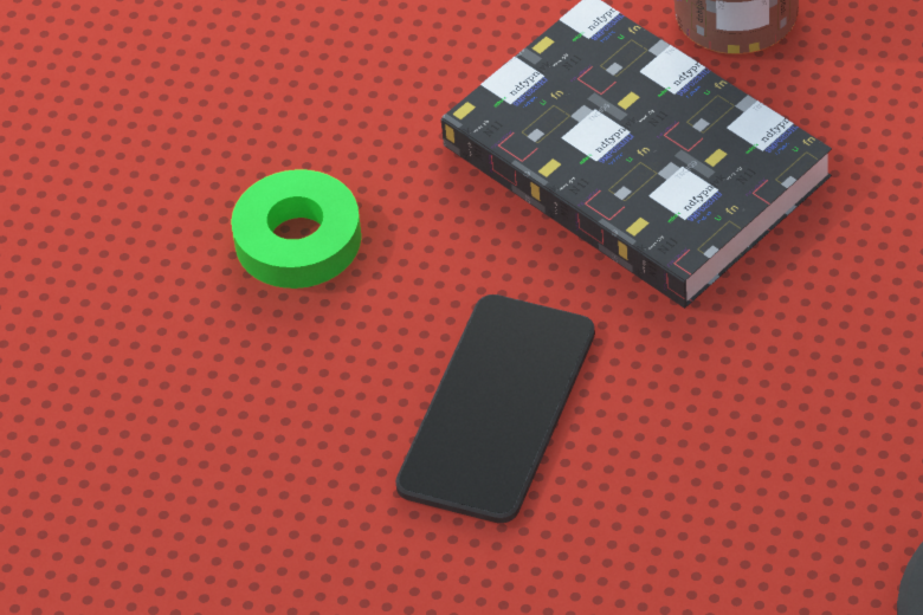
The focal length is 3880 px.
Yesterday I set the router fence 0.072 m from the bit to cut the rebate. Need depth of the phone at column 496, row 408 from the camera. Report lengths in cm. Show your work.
Actual size ~ 7.0 cm
Edge pixels: (439, 383), (552, 432)
Apparent size = sqrt((552 - 439)**2 + (432 - 383)**2) = 123 px
Depth = focal length * actual size / apparent size = 3880 * 7.0 / 123 = 220.8 cm
